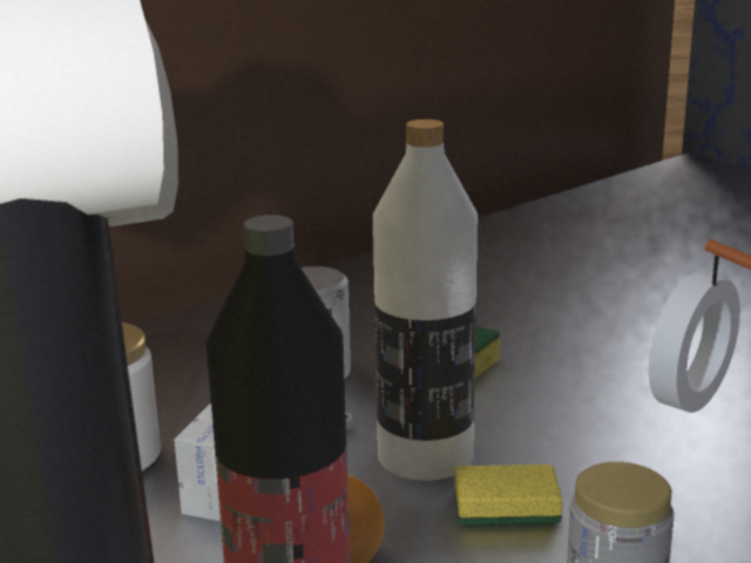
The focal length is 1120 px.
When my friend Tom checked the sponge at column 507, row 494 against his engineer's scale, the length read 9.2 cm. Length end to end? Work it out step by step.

Real size = 9.2 cm (your figure)
So the length is 9.2 cm.
